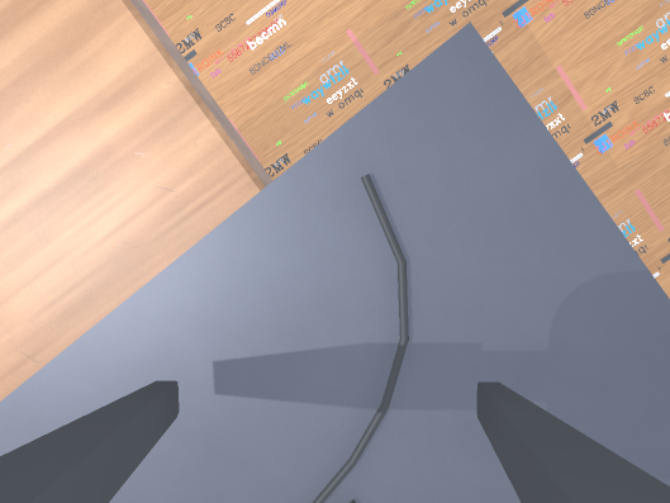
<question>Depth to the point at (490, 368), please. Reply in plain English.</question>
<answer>163 mm or so.</answer>
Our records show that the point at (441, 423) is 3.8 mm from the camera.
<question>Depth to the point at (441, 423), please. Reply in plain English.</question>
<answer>About 166 mm, going by the photo. Is 3.8 mm a typo?</answer>
